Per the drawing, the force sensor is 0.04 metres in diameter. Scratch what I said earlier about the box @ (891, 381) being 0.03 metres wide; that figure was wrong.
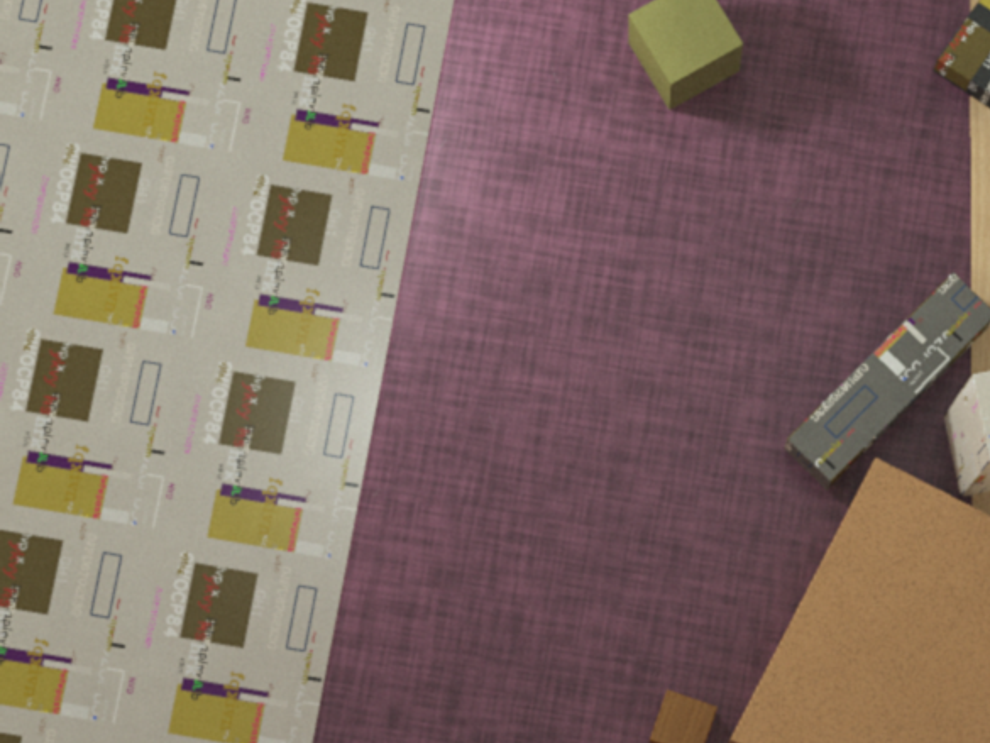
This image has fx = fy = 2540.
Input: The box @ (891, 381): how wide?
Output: about 0.05 metres
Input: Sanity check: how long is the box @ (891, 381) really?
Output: about 0.18 metres
